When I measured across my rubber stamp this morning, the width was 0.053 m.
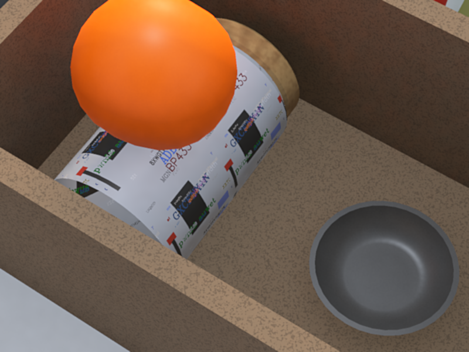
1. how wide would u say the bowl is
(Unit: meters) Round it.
About 0.08 m
